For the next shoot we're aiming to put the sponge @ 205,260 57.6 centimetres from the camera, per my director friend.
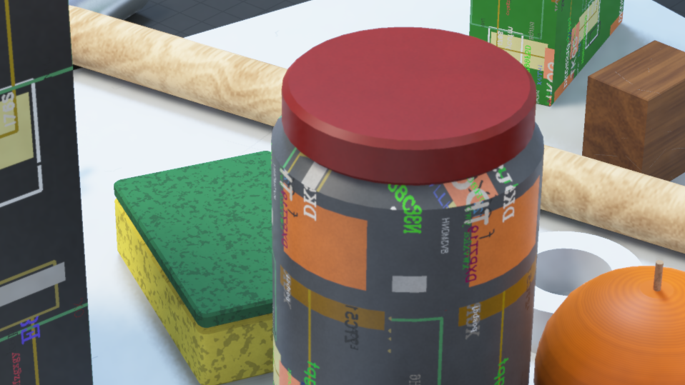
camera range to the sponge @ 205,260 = 75.9 centimetres
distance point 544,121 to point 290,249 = 29.4 centimetres
